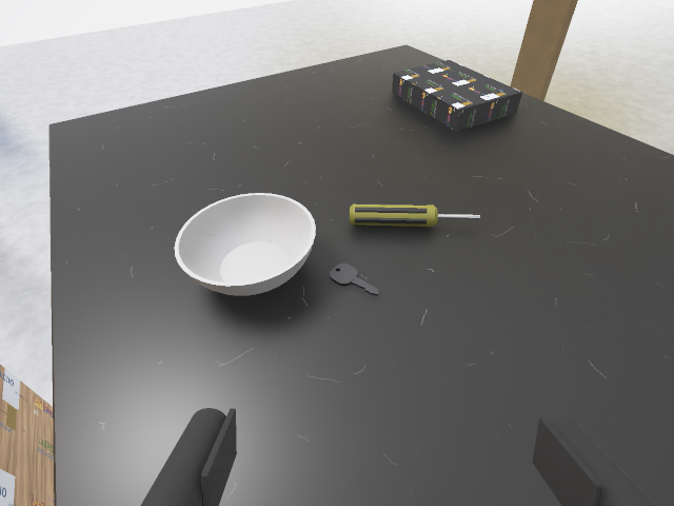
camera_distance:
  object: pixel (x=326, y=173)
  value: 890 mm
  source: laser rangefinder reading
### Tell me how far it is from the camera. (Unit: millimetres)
890 mm.

